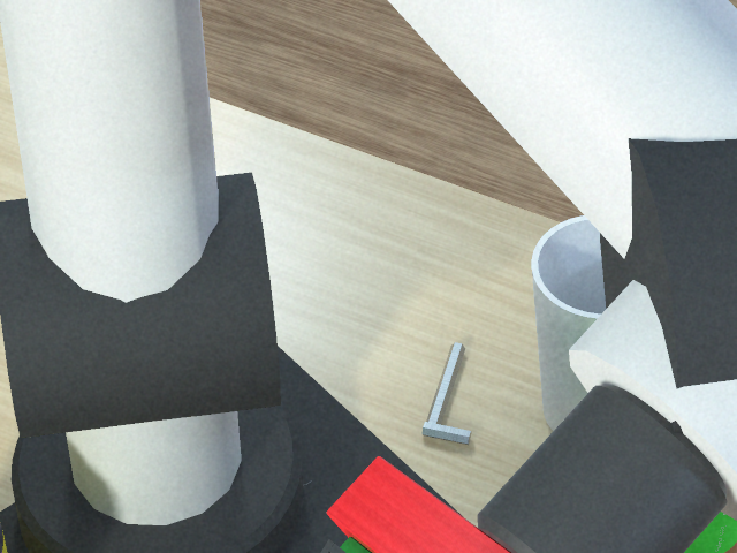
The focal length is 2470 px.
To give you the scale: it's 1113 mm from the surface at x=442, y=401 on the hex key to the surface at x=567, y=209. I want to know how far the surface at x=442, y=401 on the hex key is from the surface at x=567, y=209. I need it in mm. 1113 mm
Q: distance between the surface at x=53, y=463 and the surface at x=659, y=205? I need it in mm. 580 mm
